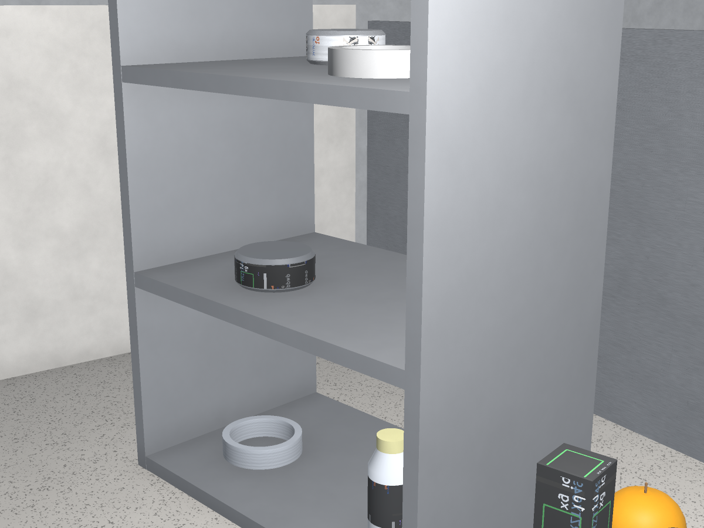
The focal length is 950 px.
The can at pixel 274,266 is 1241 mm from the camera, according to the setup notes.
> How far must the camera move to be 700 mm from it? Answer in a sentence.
That would be 541 mm.
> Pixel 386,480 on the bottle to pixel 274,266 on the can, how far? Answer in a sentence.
It comes to 308 mm.
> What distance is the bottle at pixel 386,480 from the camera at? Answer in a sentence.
The camera is 1178 mm from the bottle at pixel 386,480.
